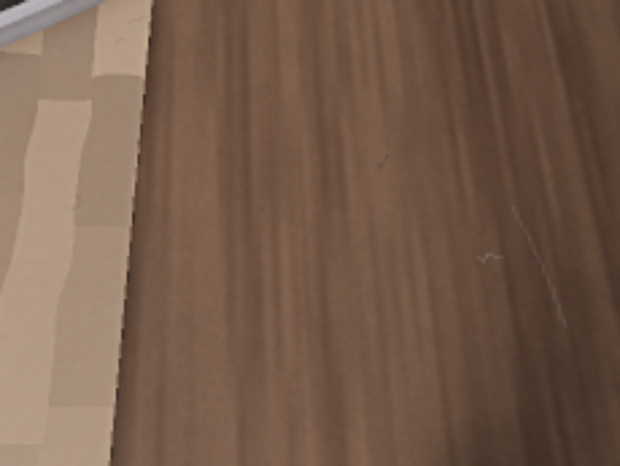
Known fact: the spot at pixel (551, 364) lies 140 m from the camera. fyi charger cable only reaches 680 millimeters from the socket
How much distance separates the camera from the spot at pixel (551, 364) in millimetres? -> Roughly 138 millimeters. The 140 m figure must have the wrong number or unit.
